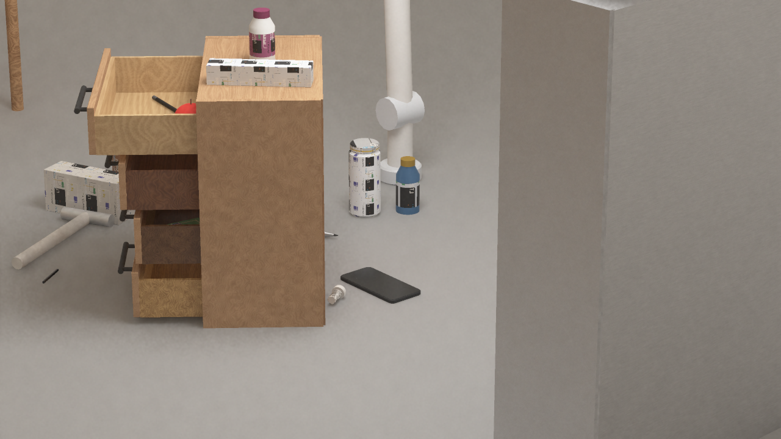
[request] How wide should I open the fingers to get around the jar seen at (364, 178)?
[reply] approximately 0.06 meters
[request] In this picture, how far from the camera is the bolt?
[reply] approximately 4.13 meters
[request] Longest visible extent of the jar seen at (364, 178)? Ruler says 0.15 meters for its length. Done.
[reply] 0.15 meters
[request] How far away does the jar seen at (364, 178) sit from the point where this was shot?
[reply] approximately 4.17 meters
